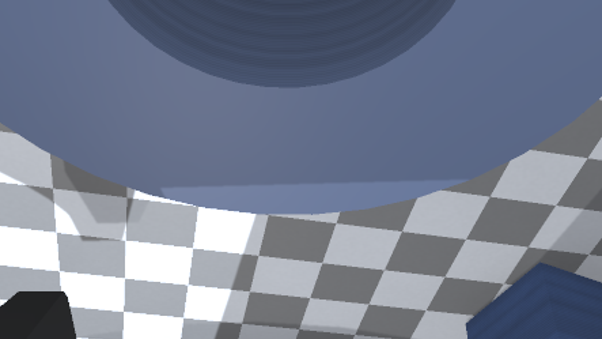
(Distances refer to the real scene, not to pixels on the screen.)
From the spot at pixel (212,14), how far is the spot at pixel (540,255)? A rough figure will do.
7 cm

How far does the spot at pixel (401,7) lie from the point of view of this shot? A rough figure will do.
7 cm

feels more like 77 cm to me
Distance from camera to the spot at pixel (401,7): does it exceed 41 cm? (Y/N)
N

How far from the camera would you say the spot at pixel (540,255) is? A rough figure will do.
12 cm

